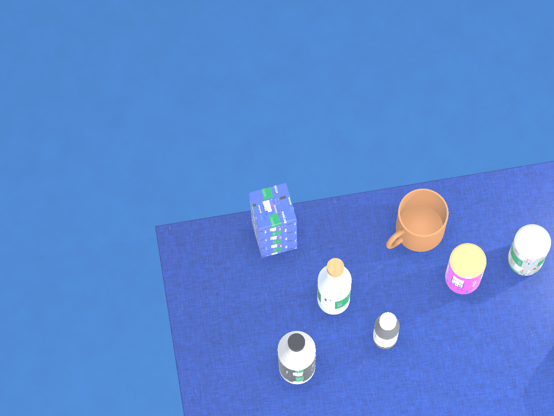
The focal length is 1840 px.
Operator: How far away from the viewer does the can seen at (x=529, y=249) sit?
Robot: 3.3 metres
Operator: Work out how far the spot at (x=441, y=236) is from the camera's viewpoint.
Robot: 3.39 metres
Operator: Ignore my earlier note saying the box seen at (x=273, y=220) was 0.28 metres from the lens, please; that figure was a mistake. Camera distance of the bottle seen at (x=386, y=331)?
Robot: 3.27 metres
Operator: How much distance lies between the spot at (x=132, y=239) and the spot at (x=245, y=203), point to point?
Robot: 0.28 metres
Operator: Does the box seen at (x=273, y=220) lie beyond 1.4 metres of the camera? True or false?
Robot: True
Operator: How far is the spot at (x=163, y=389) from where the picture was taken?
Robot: 4.28 metres
